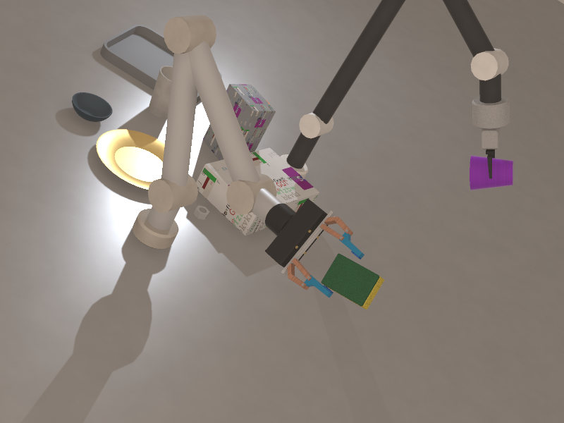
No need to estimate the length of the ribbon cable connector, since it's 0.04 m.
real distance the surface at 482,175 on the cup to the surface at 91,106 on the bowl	0.81 m
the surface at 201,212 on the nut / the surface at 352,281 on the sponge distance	0.47 m
